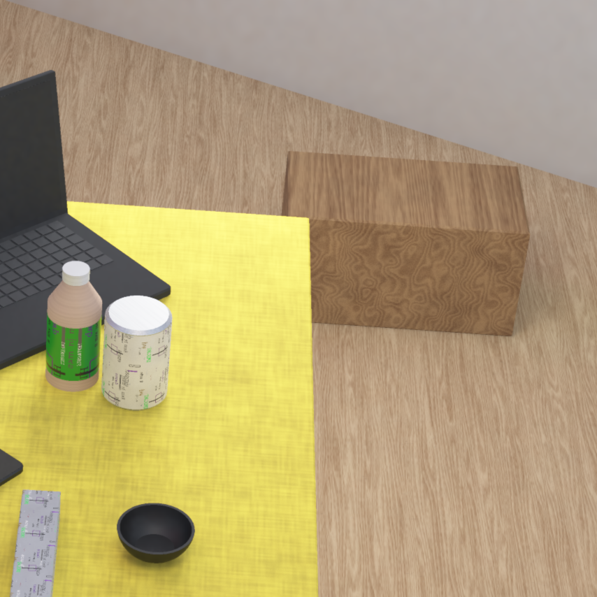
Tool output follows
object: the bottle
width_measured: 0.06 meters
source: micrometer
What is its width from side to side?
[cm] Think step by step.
Real size = 6.0 cm (from the question)
Answer: 6.0 cm
